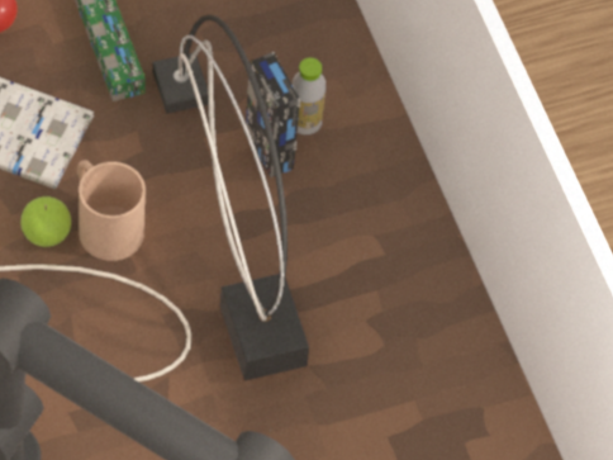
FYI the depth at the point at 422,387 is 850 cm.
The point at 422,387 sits 850 cm from the camera.
